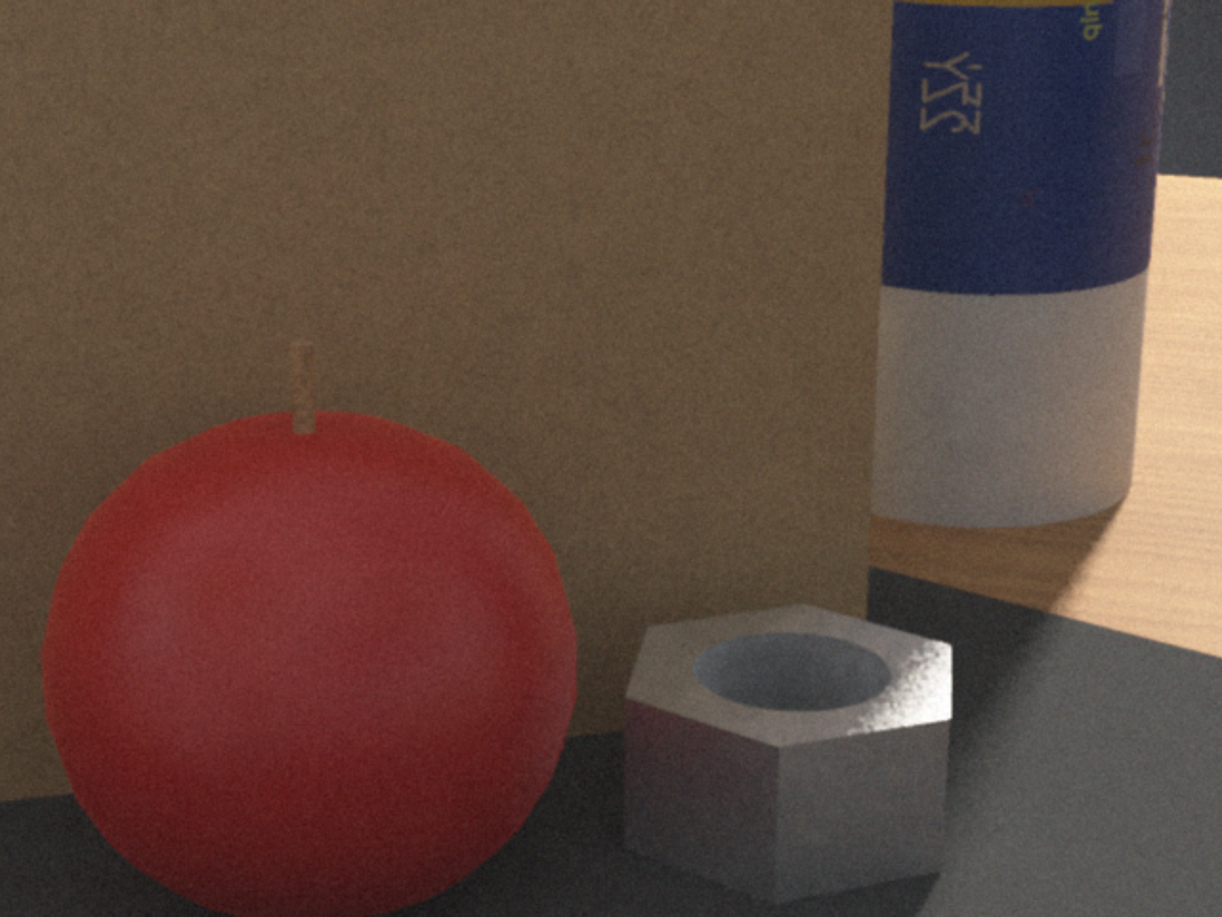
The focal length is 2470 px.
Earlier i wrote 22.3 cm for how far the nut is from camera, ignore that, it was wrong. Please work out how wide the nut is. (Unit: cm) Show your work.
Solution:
Distance from the camera: about 29.4 cm
Endpoints: (625, 754), (946, 754)
Apparent size = 946 - 625 = 321 px
True size = distance from the camera * apparent size / focal length = 29.4 * 321 / 2470 = 3.8 cm
